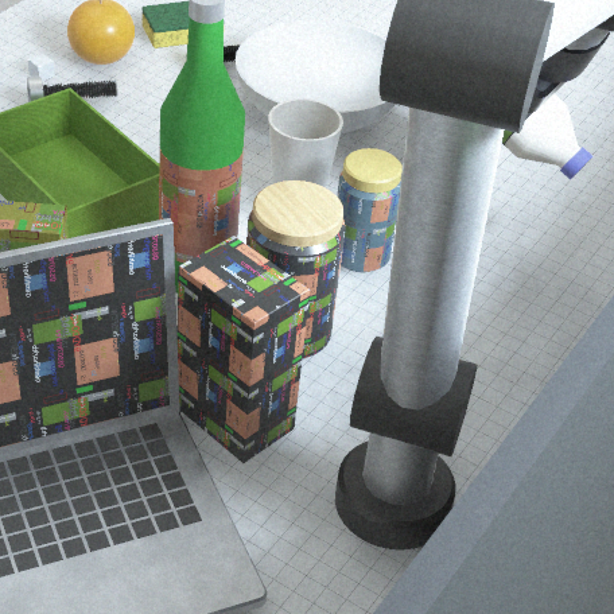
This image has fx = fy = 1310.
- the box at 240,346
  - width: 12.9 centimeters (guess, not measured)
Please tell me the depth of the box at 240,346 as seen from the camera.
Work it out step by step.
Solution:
Real span ≈ 10.6 cm
Opposite edges: (178, 347), (302, 351)
Span in the image = √((302 - 178)² + (351 - 347)²) = 124 px
Depth = focal length × real span / span in the image = 1310 × 10.6 / 124 = 112.0 cm
